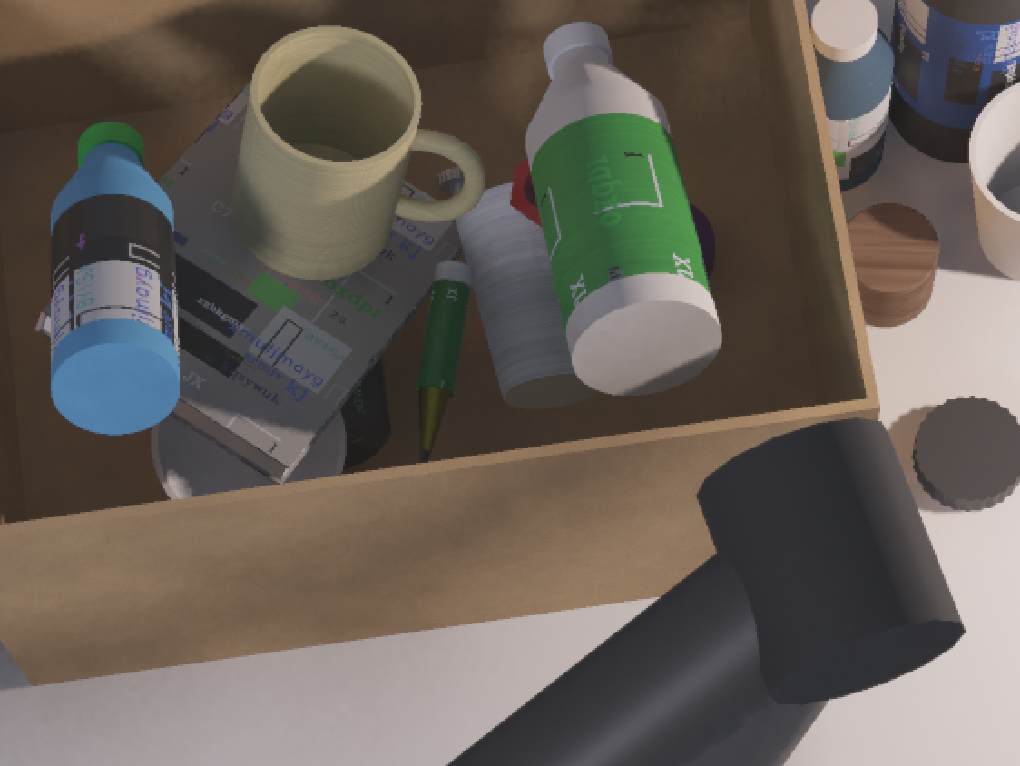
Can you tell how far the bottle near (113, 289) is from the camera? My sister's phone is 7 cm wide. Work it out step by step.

True size ≈ 5.3 cm
Edges: (51, 277), (175, 277)
Apparent size = 175 - 51 = 124 px
Focal length ≈ 3350 px
Depth = focal length × true size / apparent size = 3350 × 5.3 / 124 = 143.2 cm
